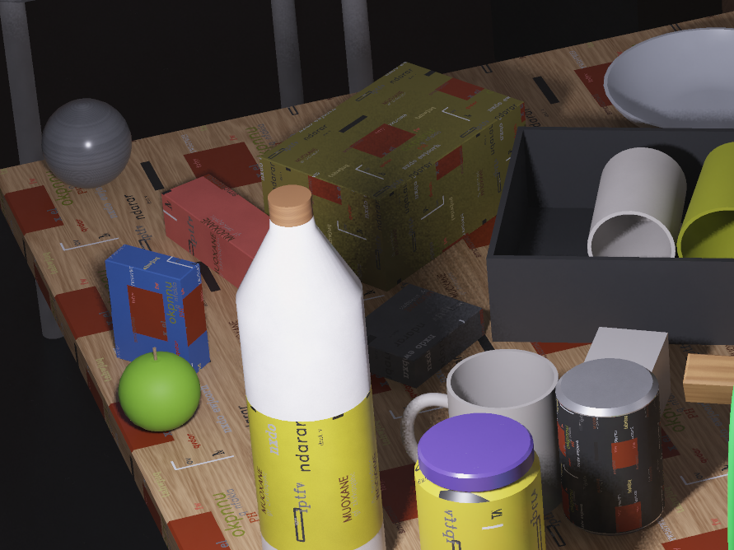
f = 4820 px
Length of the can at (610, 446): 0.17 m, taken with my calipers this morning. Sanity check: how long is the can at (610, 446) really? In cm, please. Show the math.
Real size ≈ 17.0 cm (as stated)
Answer: 17.0 cm
